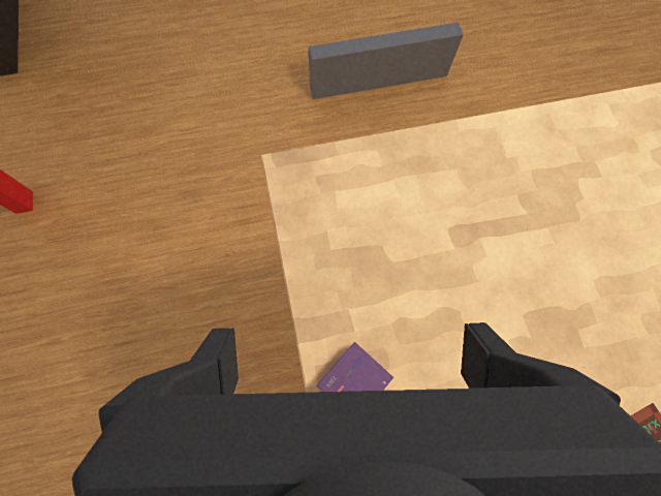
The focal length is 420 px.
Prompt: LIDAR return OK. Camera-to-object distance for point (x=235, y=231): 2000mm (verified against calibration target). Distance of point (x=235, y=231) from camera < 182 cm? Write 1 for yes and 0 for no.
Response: 0

